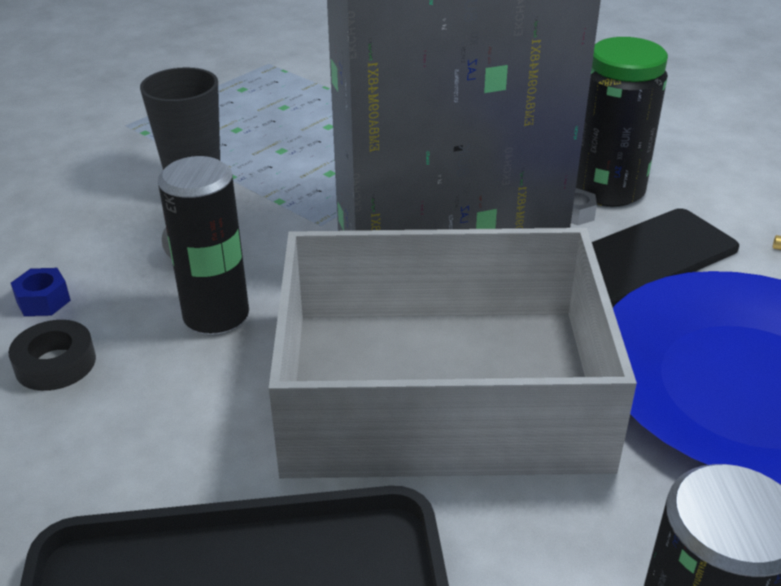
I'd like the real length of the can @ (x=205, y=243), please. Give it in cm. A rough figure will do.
14 cm

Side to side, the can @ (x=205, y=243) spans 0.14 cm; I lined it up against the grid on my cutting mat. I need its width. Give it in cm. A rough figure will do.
I think there's been a mix-up: it looks like 5 cm, not 0.14 cm.

